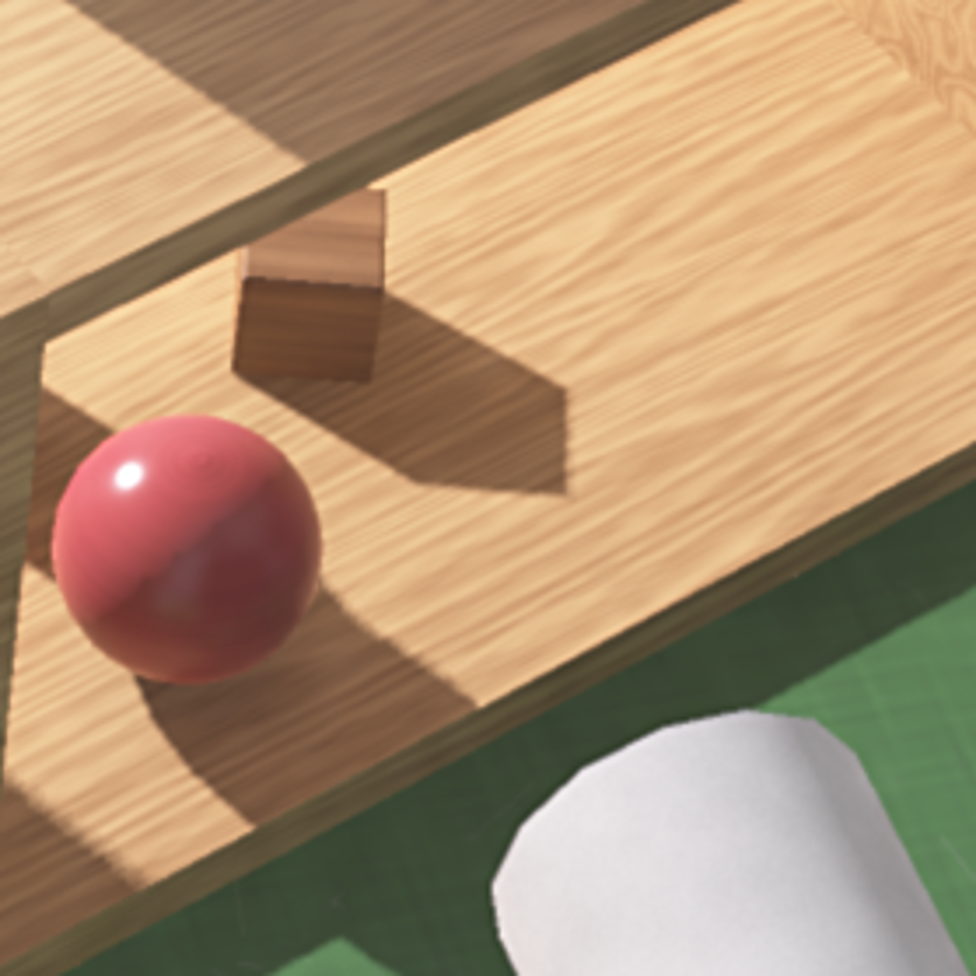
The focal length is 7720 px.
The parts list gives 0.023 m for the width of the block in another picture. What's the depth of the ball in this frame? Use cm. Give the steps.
True size ≈ 6.5 cm
Endpoints: (68, 490), (306, 608)
Apparent size = √((306 − 68)² + (608 − 490)²) = 266 px
Depth = focal length × true size ÷ apparent size = 7720 × 6.5 ÷ 266 = 188.6 cm
